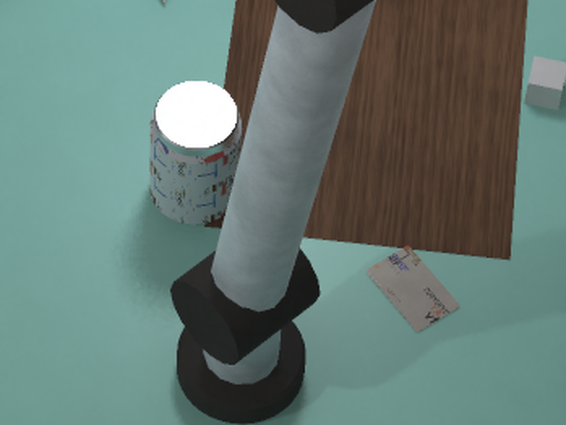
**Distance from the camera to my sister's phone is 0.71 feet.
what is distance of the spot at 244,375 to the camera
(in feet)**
About 9.1 feet.

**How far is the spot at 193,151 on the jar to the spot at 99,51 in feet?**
0.9 feet or so.

